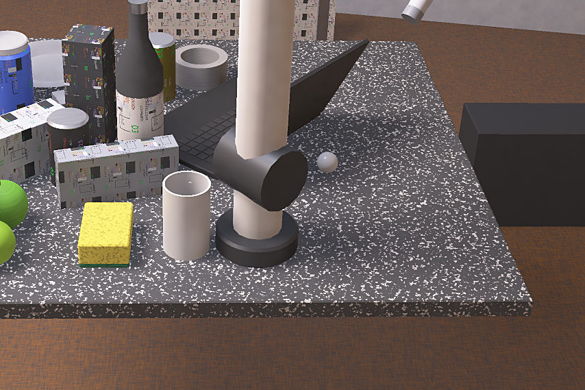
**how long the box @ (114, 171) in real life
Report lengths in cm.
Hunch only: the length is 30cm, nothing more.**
20

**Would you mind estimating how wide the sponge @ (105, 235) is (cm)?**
8

